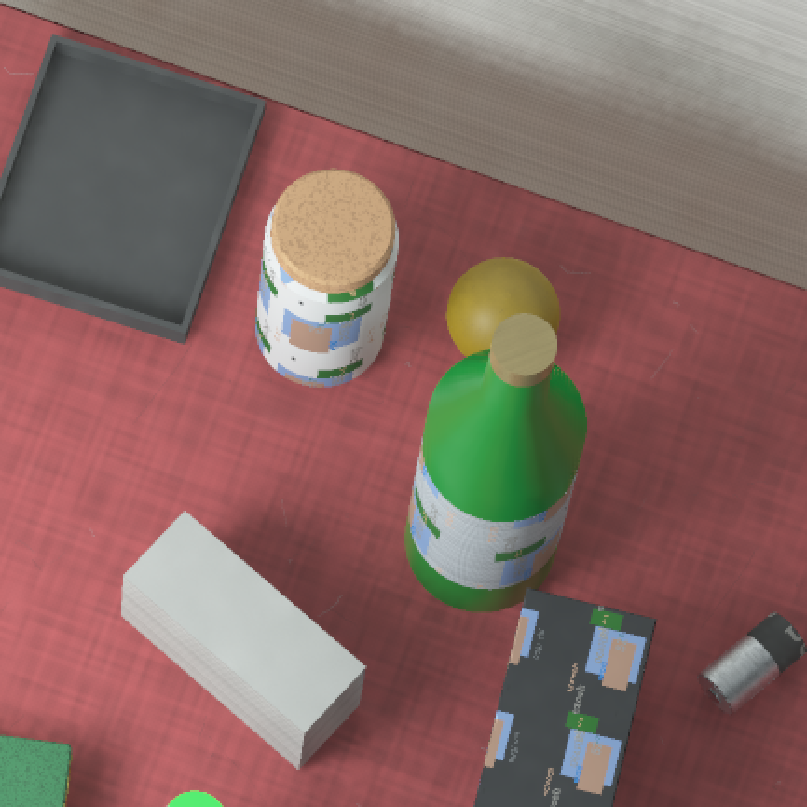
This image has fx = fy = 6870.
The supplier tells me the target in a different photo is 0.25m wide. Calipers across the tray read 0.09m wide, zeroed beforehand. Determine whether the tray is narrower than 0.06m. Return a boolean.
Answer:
False
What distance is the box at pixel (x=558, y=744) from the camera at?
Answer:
Approx. 2.58m.
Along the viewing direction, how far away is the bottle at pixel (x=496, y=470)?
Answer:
Approx. 2.51m.
